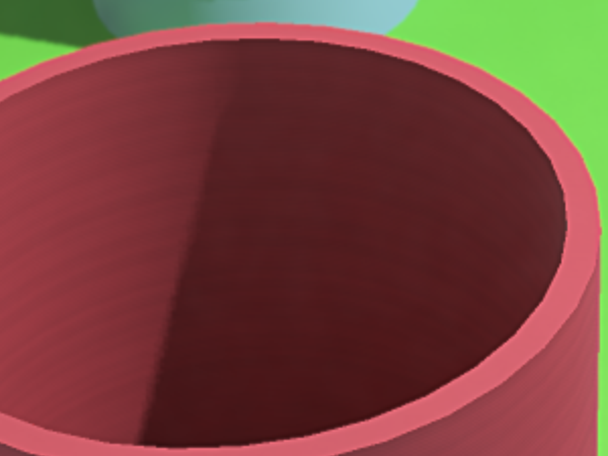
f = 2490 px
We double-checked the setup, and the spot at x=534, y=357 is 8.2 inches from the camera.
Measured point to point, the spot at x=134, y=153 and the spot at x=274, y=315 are 1.1 inches apart.
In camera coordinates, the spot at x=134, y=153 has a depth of 10.1 inches.
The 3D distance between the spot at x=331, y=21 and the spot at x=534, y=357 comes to 8.8 inches.
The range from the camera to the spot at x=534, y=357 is 8.2 inches.
